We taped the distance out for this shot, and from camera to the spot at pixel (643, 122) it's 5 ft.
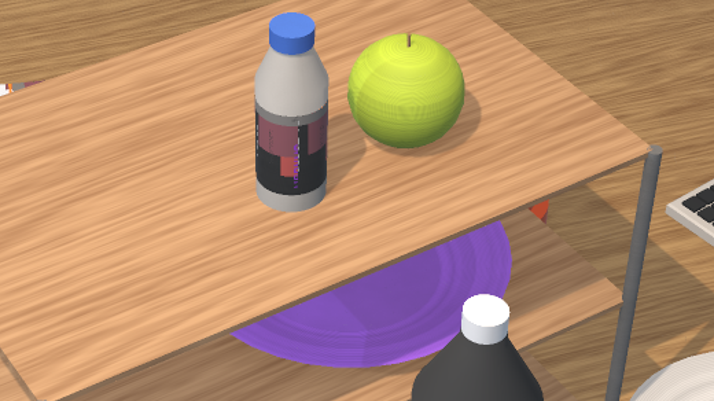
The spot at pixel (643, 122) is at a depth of 5 ft.
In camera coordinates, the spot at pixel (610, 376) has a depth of 4 ft.
